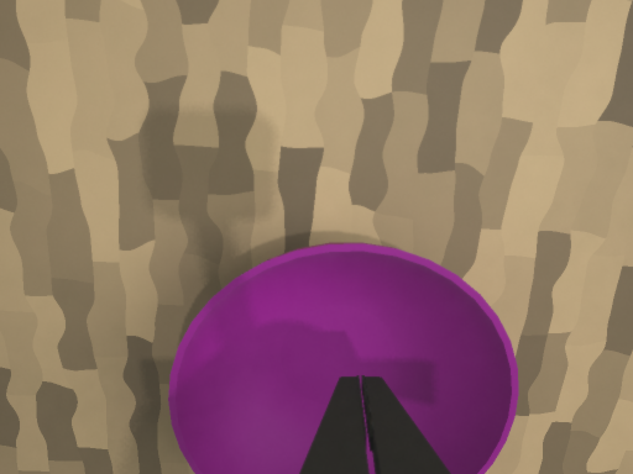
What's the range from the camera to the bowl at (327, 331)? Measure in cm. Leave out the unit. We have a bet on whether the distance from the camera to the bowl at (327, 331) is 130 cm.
21.5

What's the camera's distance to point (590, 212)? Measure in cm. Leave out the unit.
20.4

